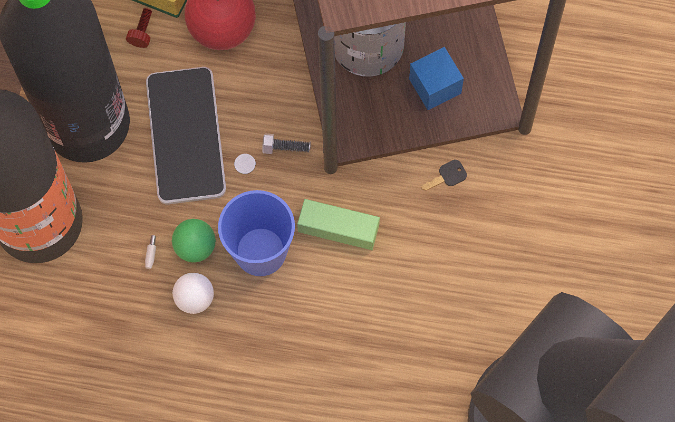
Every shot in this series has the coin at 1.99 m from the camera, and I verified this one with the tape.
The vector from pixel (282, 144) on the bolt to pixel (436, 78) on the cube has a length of 0.19 m.
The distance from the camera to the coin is 1.99 m.
